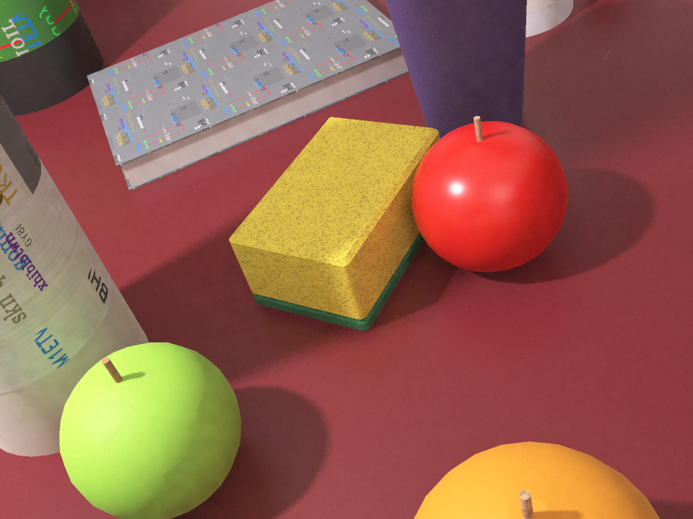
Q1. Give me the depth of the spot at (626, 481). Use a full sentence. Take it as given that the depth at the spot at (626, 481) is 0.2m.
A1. Along the camera's viewing axis, the spot at (626, 481) is 0.2m out.

